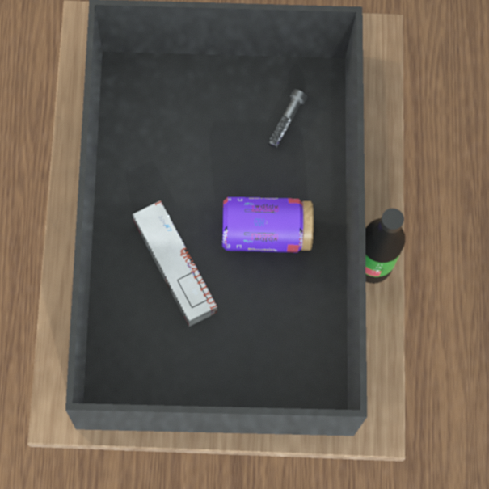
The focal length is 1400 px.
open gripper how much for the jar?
about 0.08m
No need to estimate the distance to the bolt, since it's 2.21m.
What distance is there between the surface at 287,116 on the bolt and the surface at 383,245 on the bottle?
about 0.32m
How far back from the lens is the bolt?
2.21m
